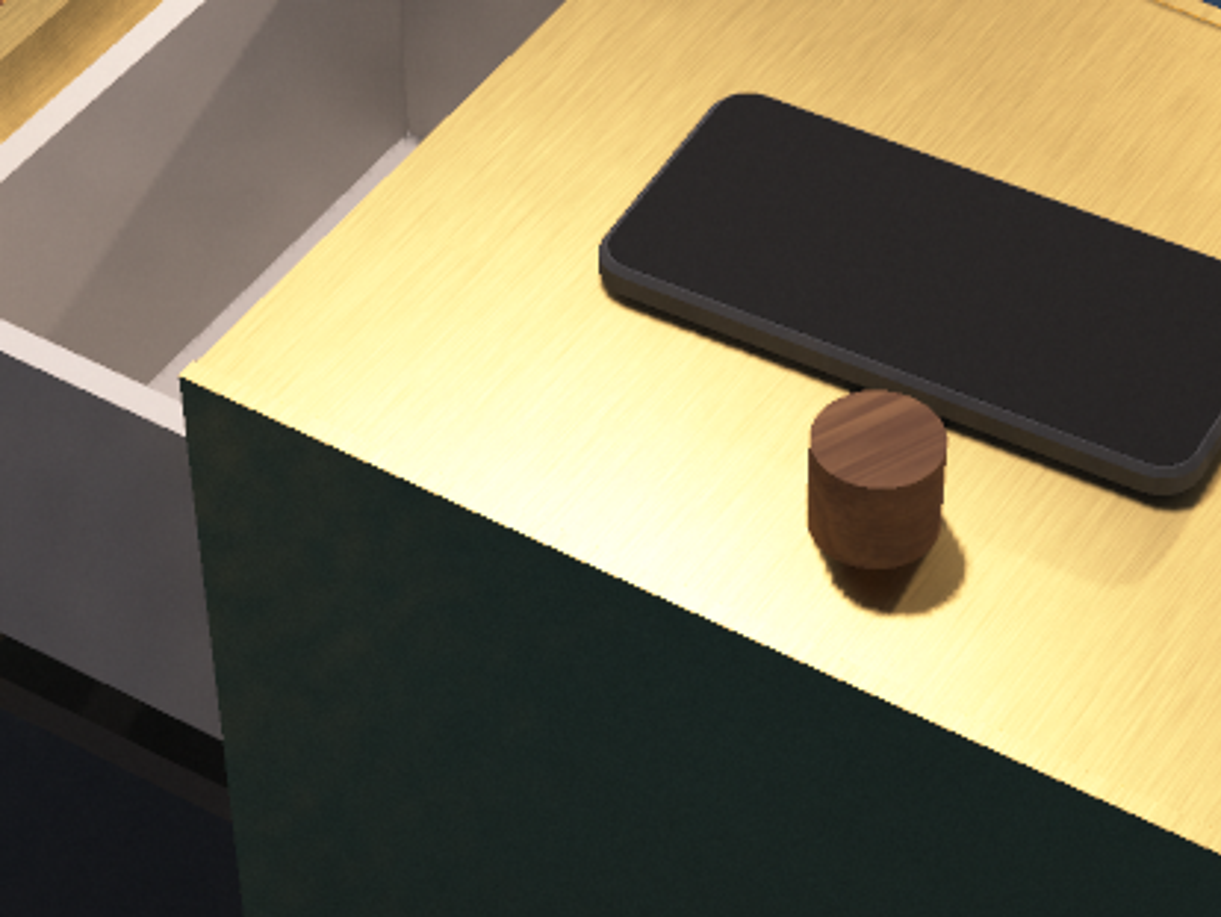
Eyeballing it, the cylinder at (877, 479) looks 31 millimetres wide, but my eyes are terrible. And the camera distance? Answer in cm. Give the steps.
Real span ≈ 2.6 cm
Endpoints: (810, 476), (943, 482)
Apparent span = √((943 - 810)² + (482 - 476)²) = 133 px
Focal length ≈ 4060 px
Distance = focal length × real span / apparent span = 4060 × 2.6 / 133 = 79.4 cm
